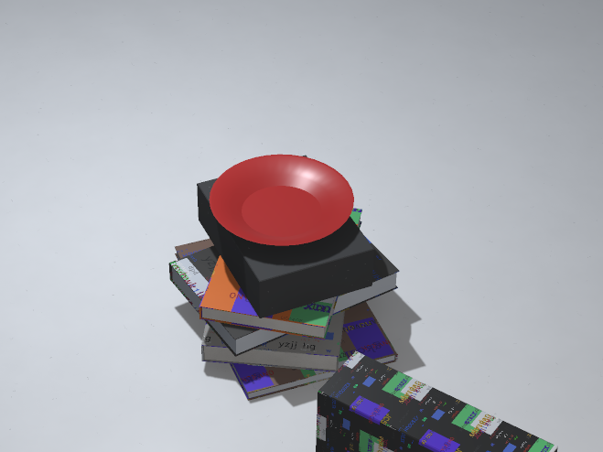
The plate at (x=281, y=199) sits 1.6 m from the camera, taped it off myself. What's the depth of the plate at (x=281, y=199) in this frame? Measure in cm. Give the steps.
Distance from the camera ~ 160.0 cm (your figure)
No estimate is needed, so the answer is 160.0 cm.
